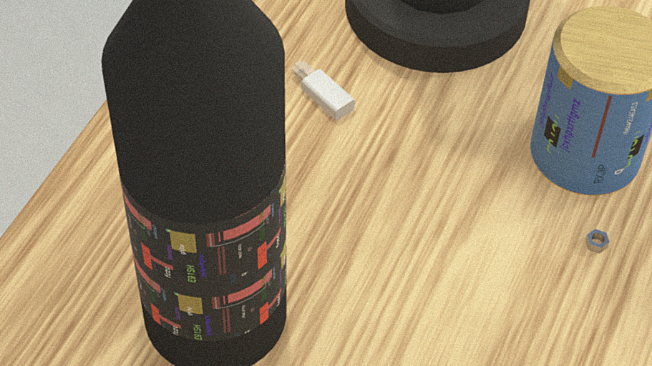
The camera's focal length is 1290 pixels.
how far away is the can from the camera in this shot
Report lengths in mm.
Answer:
777 millimeters
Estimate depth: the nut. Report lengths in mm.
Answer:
824 millimeters
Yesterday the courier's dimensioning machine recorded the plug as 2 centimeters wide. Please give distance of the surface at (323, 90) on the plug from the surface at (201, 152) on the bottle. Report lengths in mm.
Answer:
301 millimeters
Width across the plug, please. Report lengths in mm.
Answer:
20 millimeters
